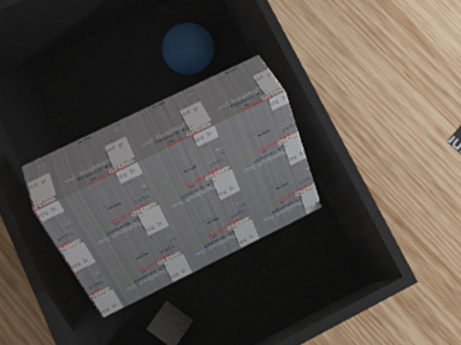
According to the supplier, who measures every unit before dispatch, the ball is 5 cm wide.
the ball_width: 5 cm.
